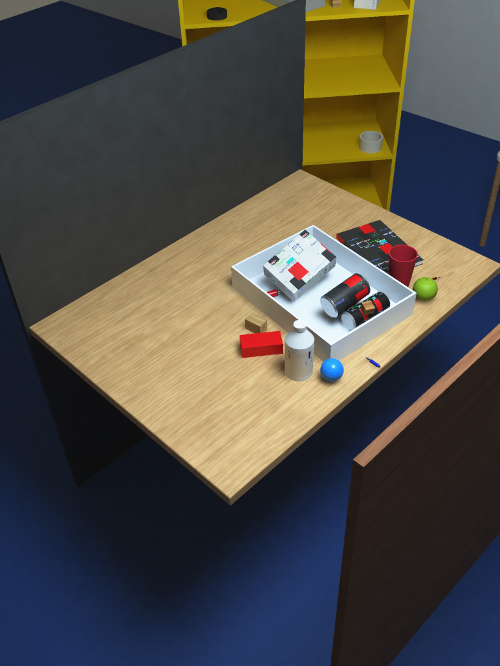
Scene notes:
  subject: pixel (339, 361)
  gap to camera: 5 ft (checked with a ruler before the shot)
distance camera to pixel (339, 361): 5 ft.
